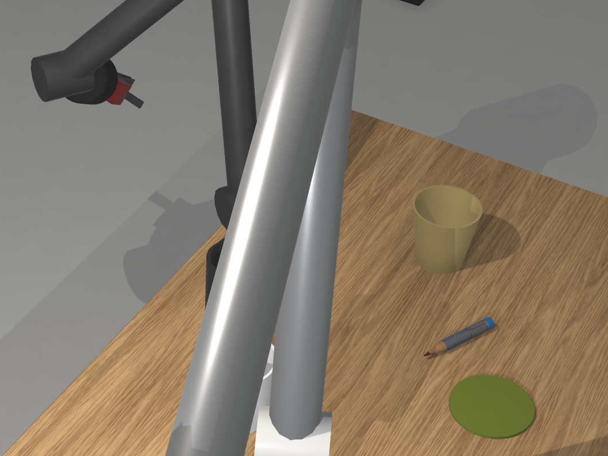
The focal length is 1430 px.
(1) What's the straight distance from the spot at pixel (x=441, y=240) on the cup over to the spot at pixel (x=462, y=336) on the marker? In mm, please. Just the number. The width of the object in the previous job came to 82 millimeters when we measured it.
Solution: 133
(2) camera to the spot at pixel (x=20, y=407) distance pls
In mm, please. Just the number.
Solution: 2475
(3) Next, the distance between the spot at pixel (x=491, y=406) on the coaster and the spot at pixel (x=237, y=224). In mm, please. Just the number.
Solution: 715
